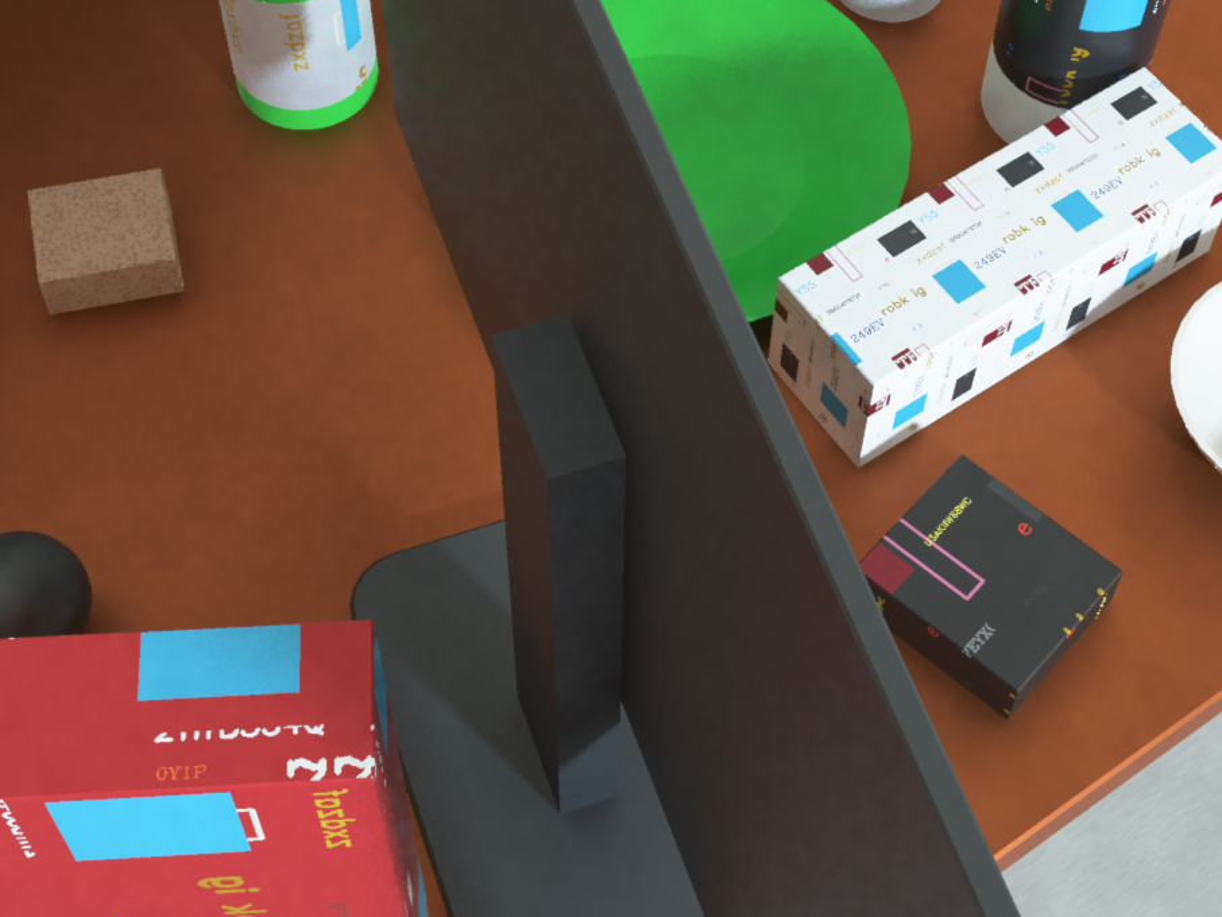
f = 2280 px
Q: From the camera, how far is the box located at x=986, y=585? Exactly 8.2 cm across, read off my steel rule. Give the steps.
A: Real size ≈ 8.2 cm (your figure)
Edges: (900, 519), (1068, 648)
Size in the image = √((1068 − 900)² + (648 − 519)²) = 212 px
Depth = focal length × real size ÷ size in the image = 2280 × 8.2 ÷ 212 = 88.2 cm
